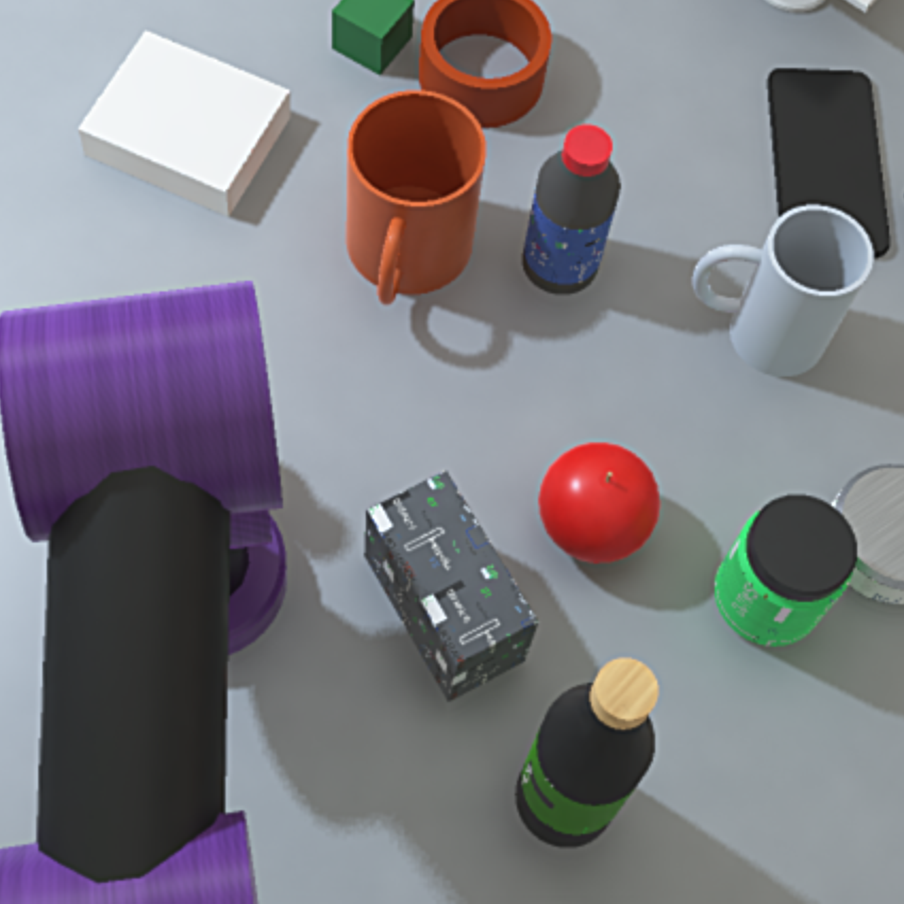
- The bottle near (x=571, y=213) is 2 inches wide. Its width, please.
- 2 inches, going by the figure you gave.
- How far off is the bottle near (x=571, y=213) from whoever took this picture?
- It's 40.7 inches away.
